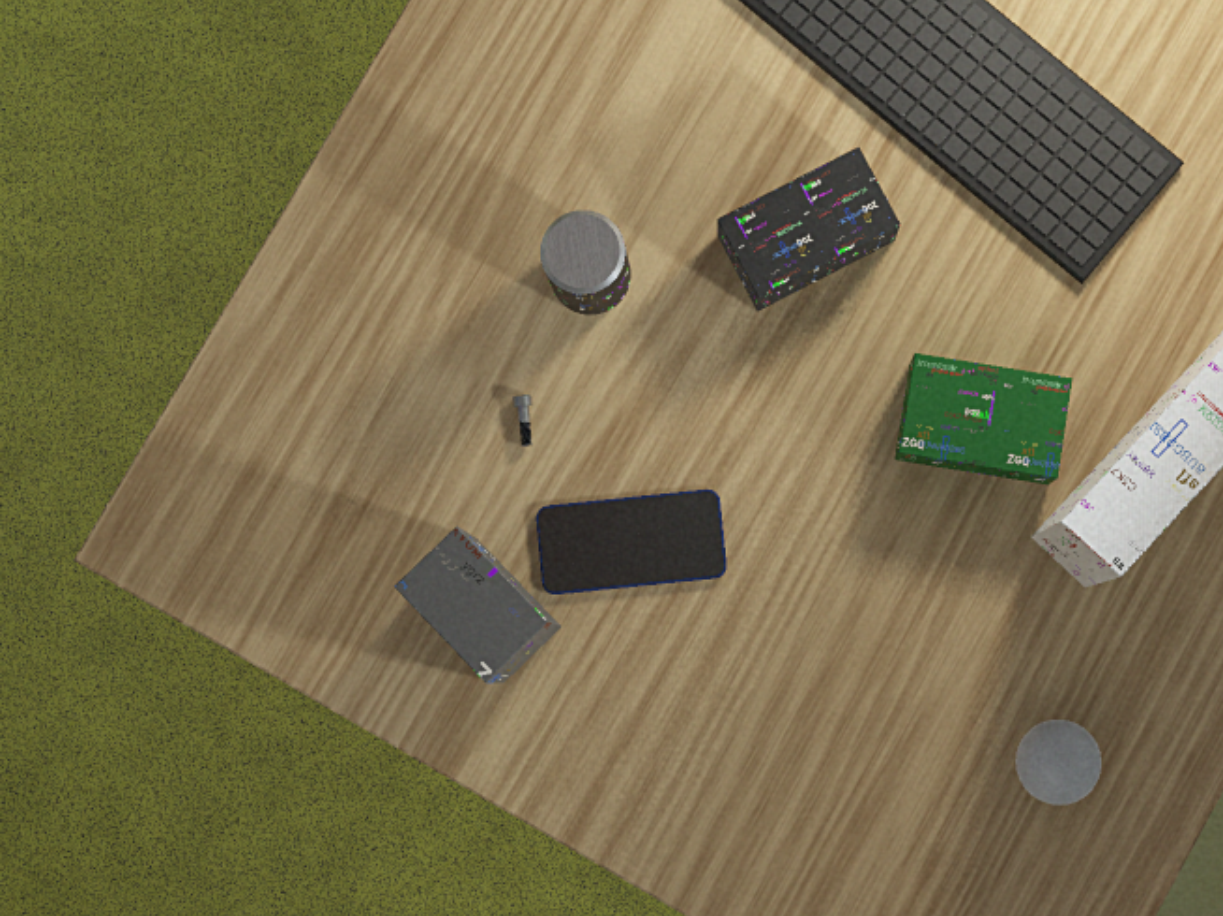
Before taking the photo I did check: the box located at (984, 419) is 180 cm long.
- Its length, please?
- About 13 cm, going by the photo. Is 180 cm a typo?
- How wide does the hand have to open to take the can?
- 6 cm
